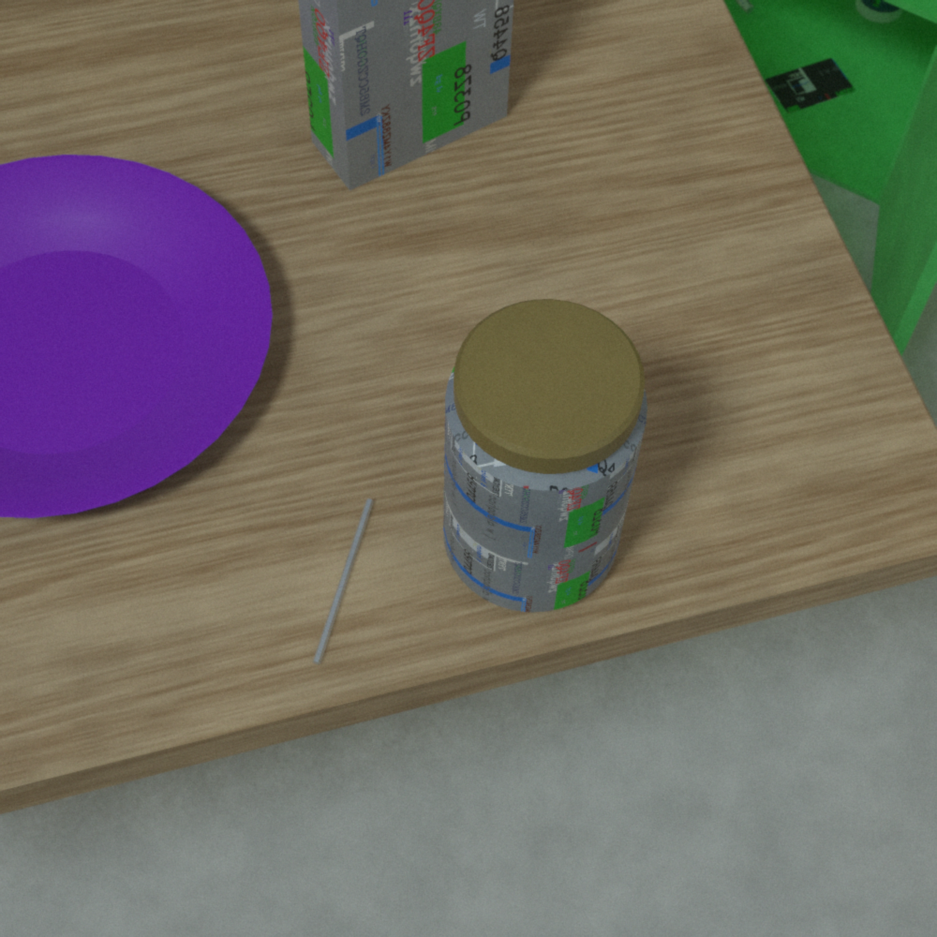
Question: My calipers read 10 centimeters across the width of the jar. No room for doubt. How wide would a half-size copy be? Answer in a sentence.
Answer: That would be 5 centimeters.

